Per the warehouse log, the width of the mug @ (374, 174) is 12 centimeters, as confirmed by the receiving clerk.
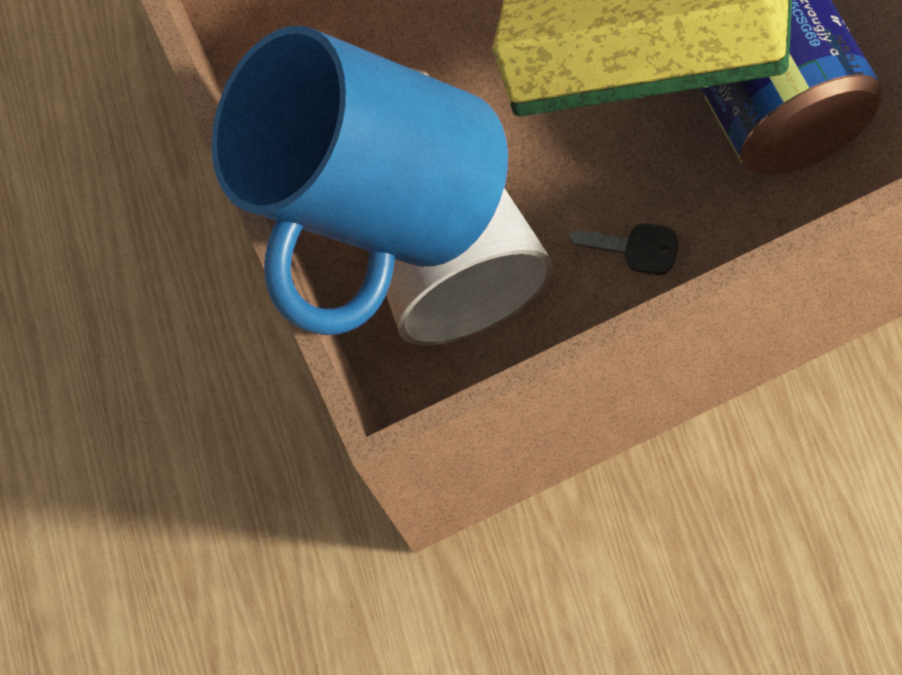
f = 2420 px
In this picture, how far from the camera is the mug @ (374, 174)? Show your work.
Actual size: about 12.0 cm (from the question)
Opposite edges: (212, 139), (470, 245)
Size in pixels = sqrt((470 - 212)^2 + (245 - 139)^2) = 279 px
Distance from the camera = focal length * actual size / size in pixels = 2420 * 12.0 / 279 = 104.1 cm
